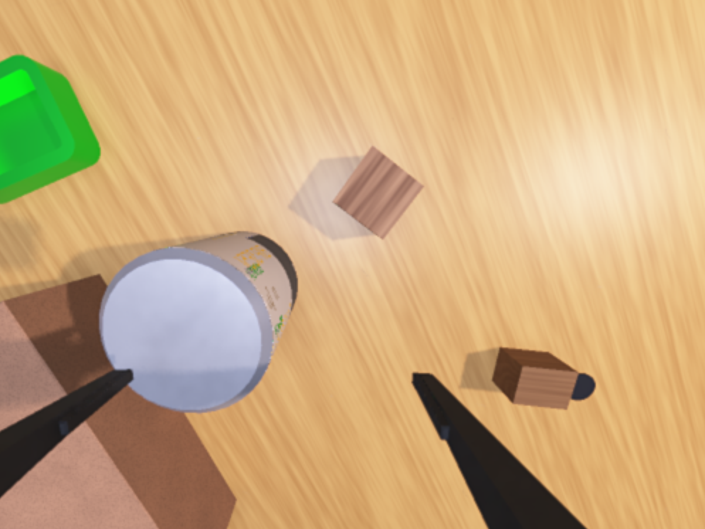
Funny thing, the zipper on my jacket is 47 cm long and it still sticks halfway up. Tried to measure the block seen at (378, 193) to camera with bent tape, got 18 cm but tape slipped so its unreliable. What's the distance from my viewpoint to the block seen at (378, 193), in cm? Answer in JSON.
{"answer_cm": 20.2}

